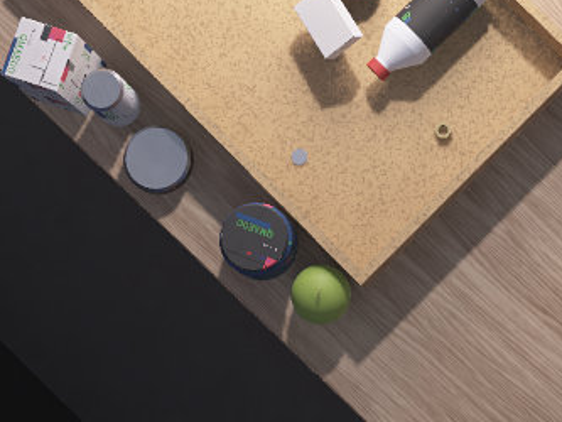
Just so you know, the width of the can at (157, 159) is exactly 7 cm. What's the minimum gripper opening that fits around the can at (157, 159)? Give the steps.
Real size = 7.0 cm, as given
No estimate is needed, so the answer is 7.0 cm.
